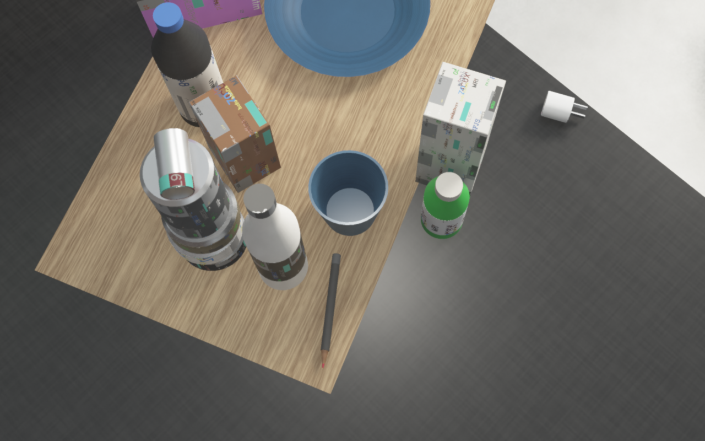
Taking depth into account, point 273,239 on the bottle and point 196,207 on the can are 3.3 inches apart.
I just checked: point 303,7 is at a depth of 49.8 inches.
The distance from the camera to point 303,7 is 49.8 inches.
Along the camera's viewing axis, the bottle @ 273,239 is 37.9 inches out.
